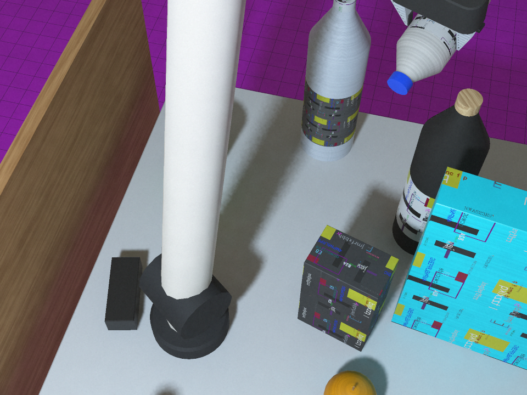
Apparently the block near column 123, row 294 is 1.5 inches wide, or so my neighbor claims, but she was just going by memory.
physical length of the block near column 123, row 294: 4.1 inches
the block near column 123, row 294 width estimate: 1.7 inches
